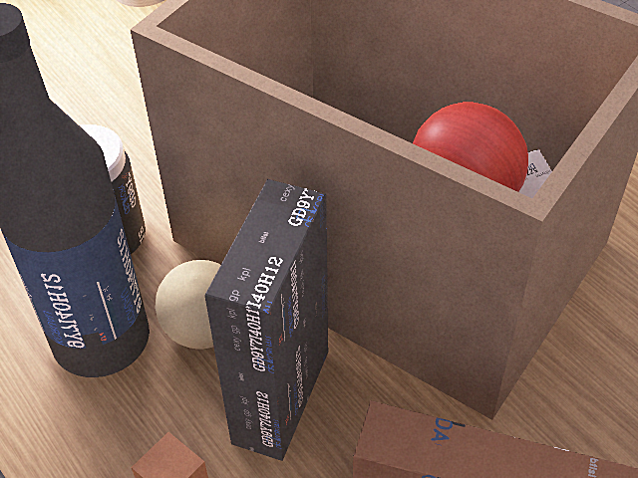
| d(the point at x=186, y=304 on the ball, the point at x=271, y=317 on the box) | 0.16 metres |
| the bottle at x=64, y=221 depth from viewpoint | 0.59 metres |
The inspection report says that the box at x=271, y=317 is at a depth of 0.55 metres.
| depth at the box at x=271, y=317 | 0.55 metres |
